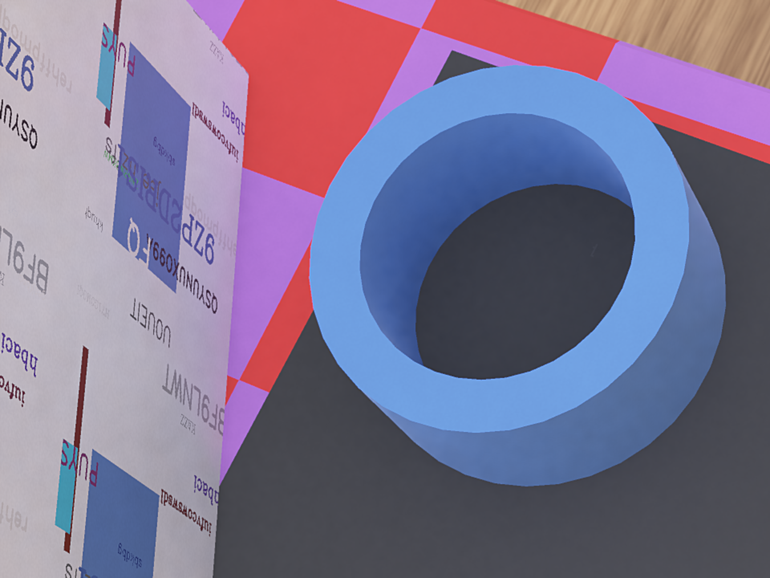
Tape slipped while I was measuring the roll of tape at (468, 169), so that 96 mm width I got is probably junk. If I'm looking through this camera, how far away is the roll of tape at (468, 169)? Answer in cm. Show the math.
Real size ~ 11.4 cm
Endpoints: (375, 125), (672, 422)
Apparent size = sqrt((672 - 375)**2 + (422 - 125)**2) = 420 px
Focal length ~ 2420 px
Depth = focal length * real size / apparent size = 2420 * 11.4 / 420 = 65.7 cm
